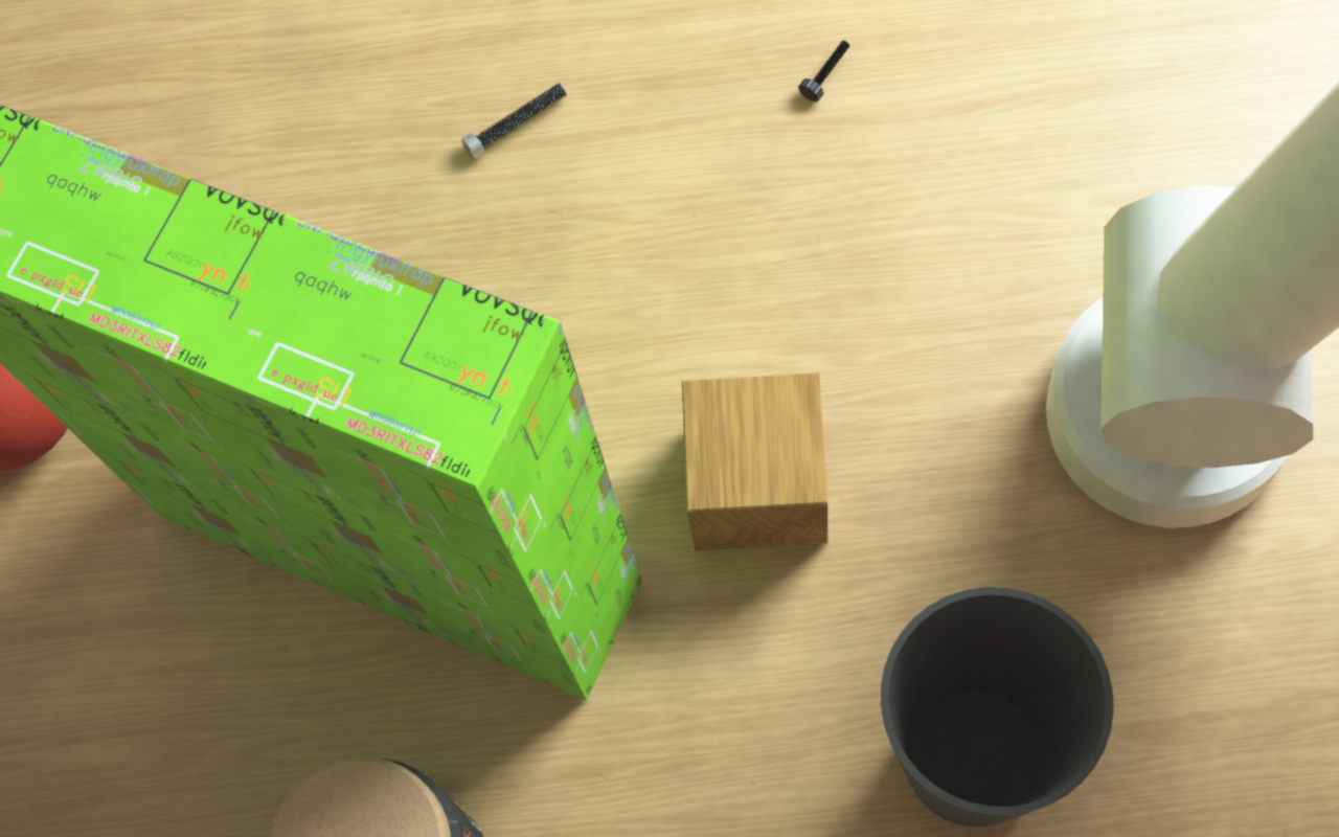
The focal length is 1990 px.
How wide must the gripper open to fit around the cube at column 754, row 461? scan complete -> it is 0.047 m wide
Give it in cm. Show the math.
Actual size: about 4.7 cm (your figure)
Answer: 4.7 cm
